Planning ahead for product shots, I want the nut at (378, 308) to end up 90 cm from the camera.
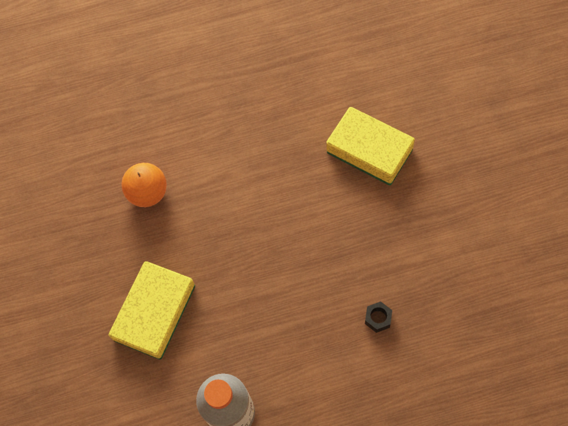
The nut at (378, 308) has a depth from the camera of 104.8 cm.
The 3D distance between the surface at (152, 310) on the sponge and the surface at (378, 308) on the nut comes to 28.7 cm.
